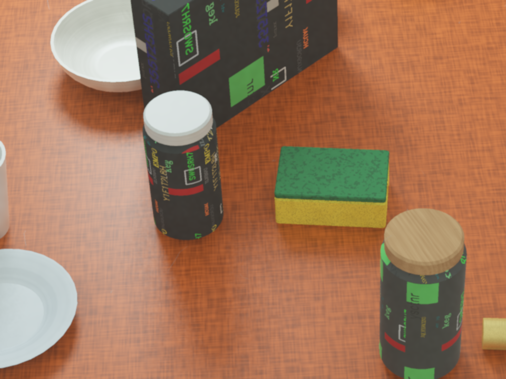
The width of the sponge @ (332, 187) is 0.3 feet.
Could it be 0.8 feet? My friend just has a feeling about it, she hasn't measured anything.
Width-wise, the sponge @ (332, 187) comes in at 0.3 feet.
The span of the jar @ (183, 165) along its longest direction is 0.5 feet.
